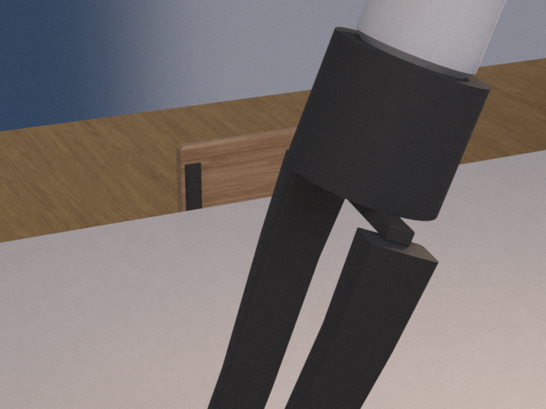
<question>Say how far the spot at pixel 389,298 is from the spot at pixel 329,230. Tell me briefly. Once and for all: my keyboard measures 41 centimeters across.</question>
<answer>About 9.1 centimeters.</answer>
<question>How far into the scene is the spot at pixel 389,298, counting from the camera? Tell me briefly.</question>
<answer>43.7 centimeters from the camera.</answer>
